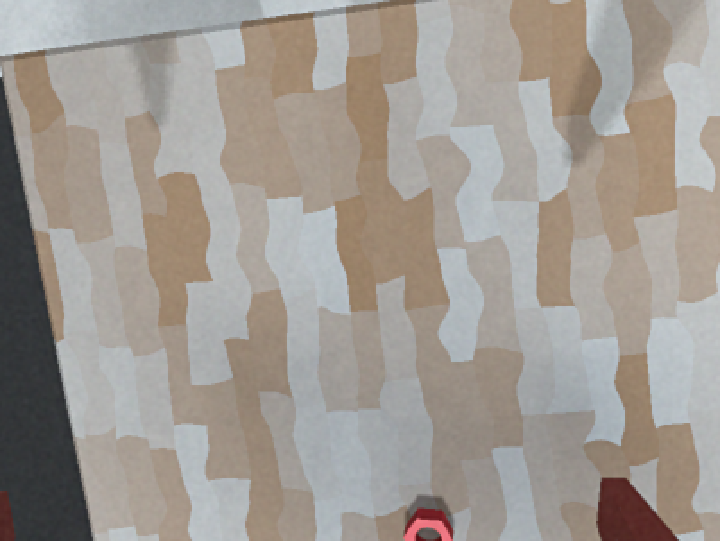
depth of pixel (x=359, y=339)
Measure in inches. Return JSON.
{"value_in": 9.7}
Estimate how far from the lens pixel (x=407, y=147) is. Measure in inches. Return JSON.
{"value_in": 9.1}
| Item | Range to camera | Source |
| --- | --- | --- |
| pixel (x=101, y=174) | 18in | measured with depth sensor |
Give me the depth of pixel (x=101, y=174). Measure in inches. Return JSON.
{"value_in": 18}
